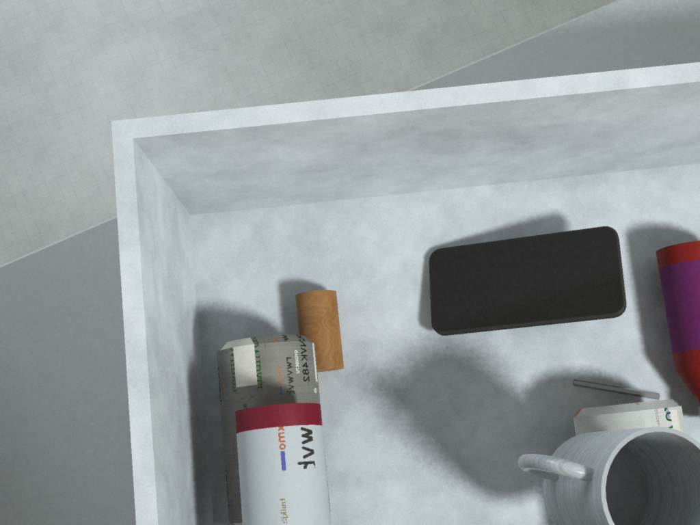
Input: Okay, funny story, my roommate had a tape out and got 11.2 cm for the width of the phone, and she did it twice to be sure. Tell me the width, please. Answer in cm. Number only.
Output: 11.2
